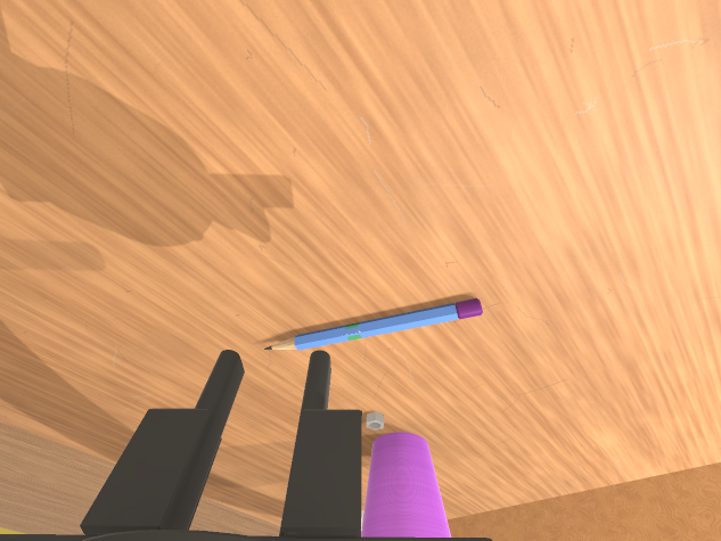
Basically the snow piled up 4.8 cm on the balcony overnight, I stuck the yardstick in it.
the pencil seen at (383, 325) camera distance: 17.8 cm.
